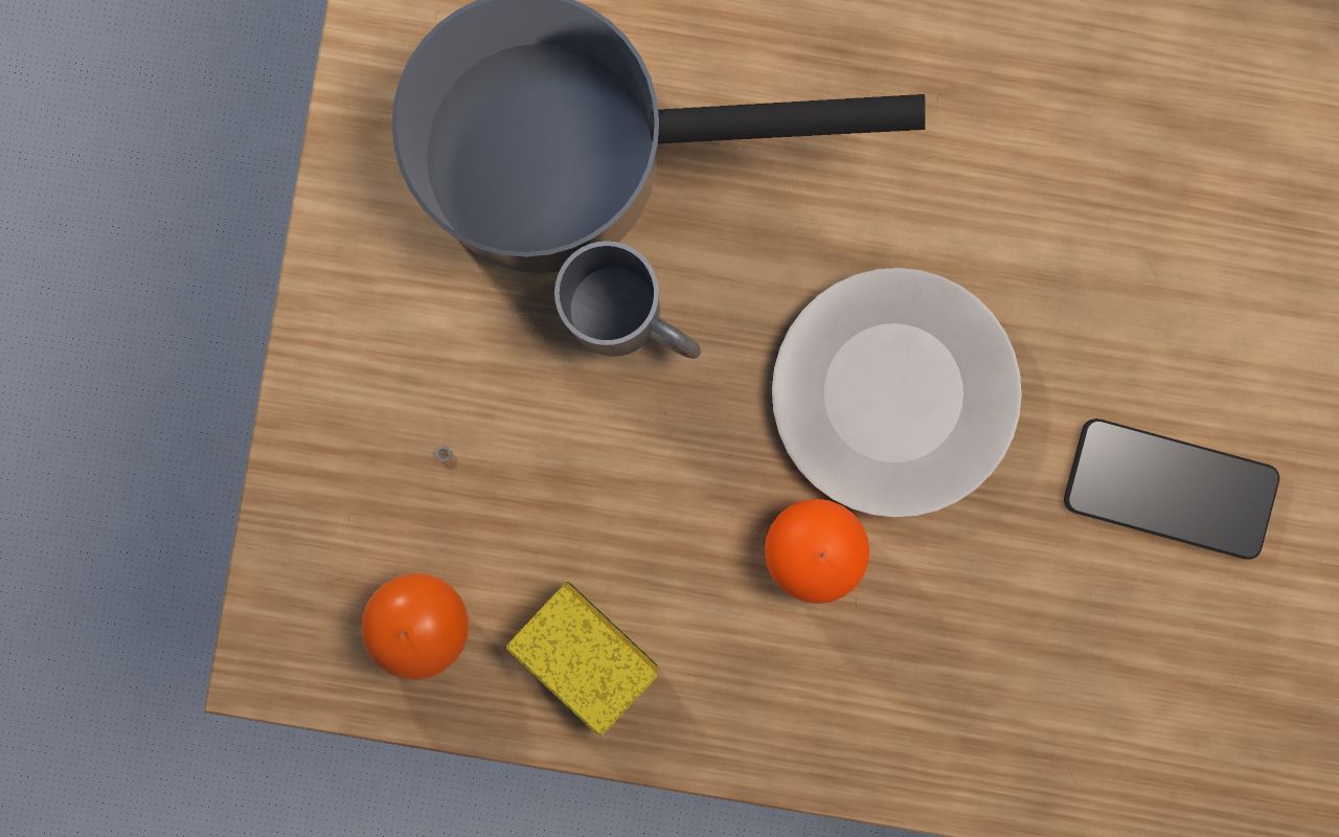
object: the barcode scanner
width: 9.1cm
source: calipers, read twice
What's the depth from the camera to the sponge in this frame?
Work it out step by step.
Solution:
Actual size ≈ 6.0 cm
Edge pixels: (552, 691), (614, 626)
Apparent size = sqrt((614 - 552)^2 + (691 - 626)^2) = 90 px
Focal length ≈ 1320 px
Distance = focal length * actual size / apparent size = 1320 * 6.0 / 90 = 88.0 cm
